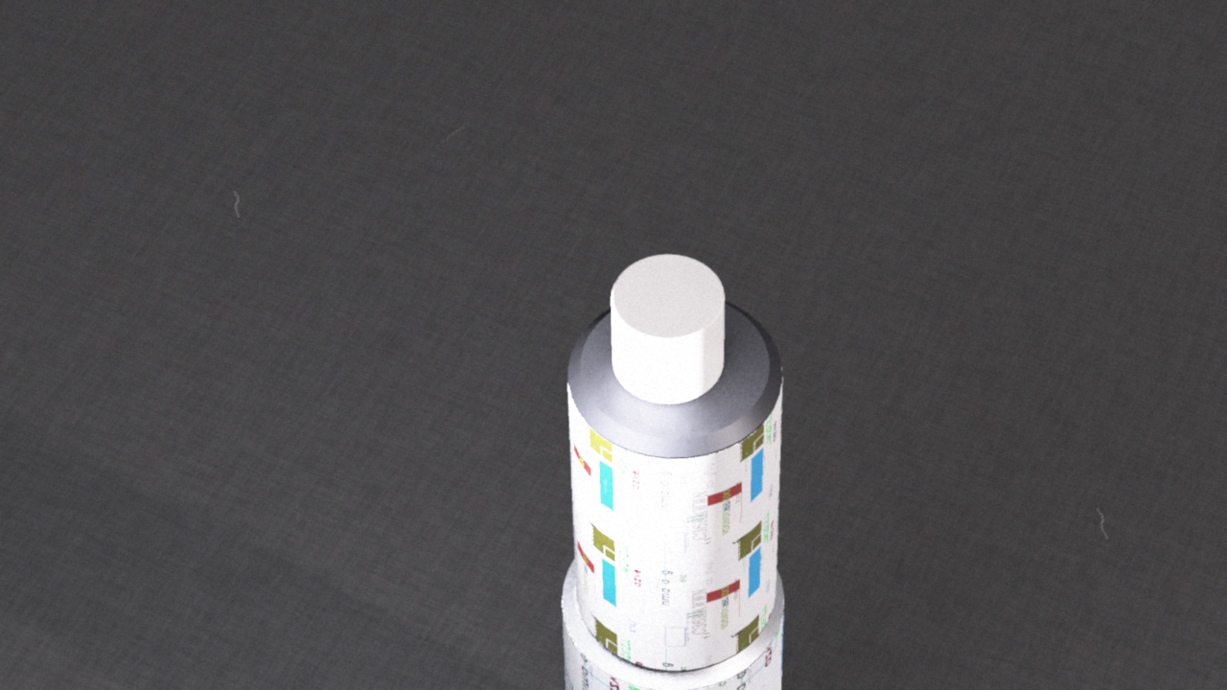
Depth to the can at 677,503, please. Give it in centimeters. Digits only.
113.1
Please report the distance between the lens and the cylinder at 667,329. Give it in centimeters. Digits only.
109.9
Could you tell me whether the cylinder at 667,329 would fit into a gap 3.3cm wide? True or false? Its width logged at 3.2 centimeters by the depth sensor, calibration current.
True
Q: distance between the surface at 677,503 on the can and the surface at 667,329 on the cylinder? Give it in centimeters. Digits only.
5.9
